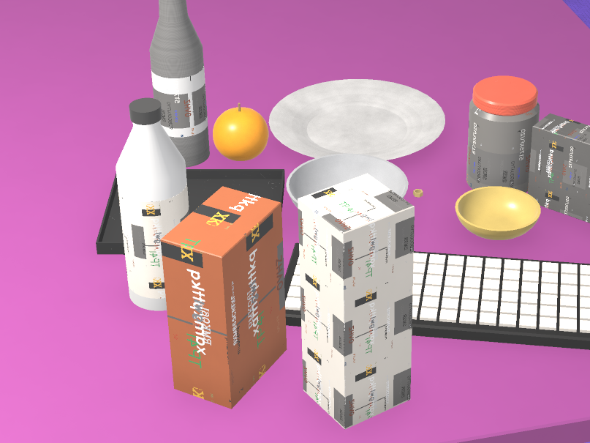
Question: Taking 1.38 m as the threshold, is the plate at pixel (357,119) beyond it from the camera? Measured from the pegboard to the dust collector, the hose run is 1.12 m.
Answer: Yes.

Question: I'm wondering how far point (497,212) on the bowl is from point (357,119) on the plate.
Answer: 0.26 m.

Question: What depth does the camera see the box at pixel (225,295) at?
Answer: 1.24 m.

